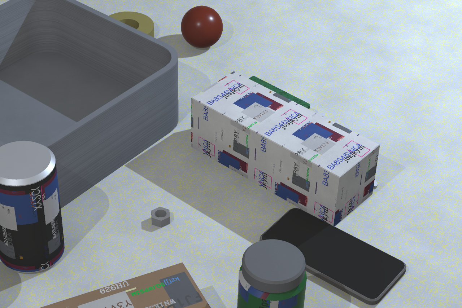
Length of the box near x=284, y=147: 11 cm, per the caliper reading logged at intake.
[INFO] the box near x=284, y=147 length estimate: 11 cm
